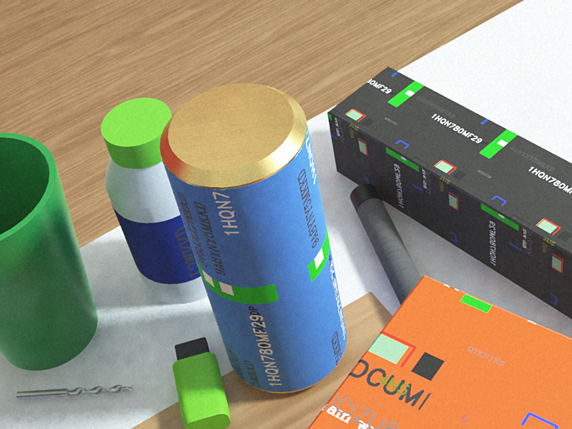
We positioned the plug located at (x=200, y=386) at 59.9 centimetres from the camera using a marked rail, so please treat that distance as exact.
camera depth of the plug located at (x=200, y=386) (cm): 59.9
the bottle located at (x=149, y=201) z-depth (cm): 60
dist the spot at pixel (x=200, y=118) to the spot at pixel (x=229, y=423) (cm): 18.6
